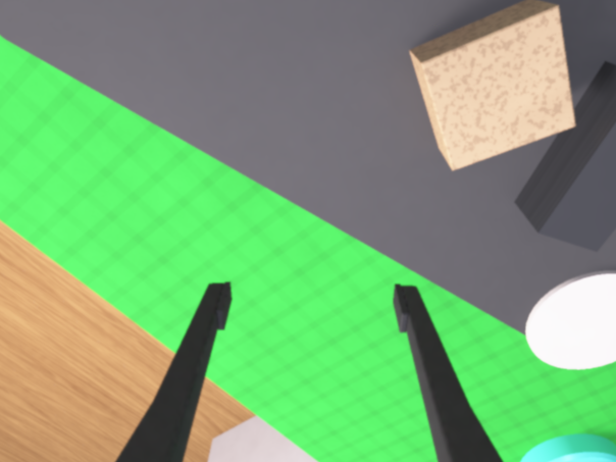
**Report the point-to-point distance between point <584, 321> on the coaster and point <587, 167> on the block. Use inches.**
roughly 5.9 inches

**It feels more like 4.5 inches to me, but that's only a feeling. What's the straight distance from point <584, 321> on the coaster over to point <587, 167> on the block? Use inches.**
roughly 5.9 inches

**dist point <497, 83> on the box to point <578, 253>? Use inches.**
roughly 6.1 inches

